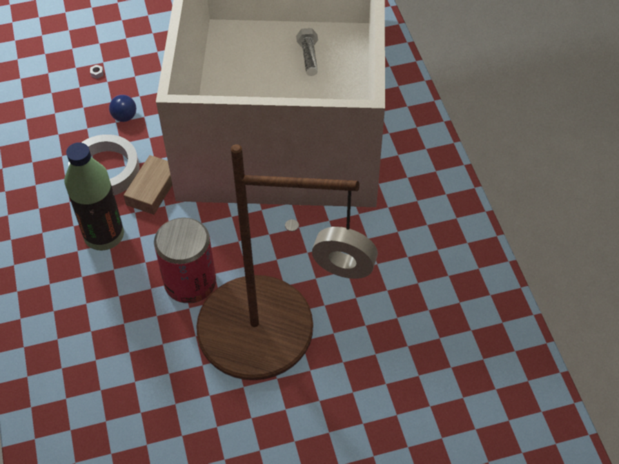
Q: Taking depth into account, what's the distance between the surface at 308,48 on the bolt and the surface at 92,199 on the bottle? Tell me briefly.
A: Looks like 1.6 ft.
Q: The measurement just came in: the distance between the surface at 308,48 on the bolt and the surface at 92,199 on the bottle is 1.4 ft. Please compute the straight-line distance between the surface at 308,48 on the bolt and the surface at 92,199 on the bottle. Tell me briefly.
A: According to the information above, 1.4 ft.
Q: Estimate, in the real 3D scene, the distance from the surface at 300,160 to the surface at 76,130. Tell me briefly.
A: It comes to 1.2 ft.
